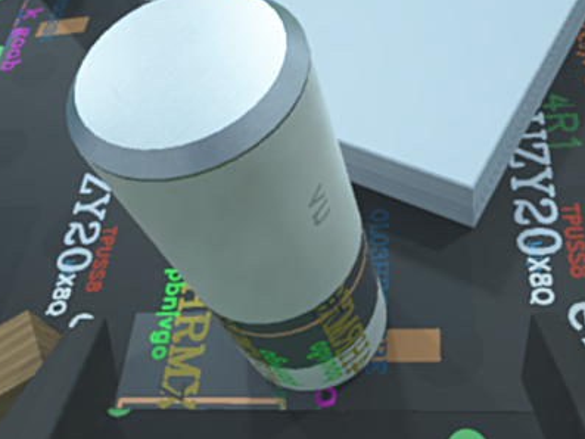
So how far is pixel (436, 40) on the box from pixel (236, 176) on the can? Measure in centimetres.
The direct distance between pixel (436, 40) on the box and pixel (236, 176) on the can works out to 16.9 centimetres.

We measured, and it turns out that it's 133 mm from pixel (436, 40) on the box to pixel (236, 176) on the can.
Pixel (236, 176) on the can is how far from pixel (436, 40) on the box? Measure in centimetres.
Straight-line distance, pixel (436, 40) on the box to pixel (236, 176) on the can: 13.3 centimetres.

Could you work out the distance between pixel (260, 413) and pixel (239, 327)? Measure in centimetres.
The 3D distance between pixel (260, 413) and pixel (239, 327) comes to 4.6 centimetres.

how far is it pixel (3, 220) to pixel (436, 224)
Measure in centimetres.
The segment joining pixel (3, 220) and pixel (436, 224) has a length of 15.2 centimetres.

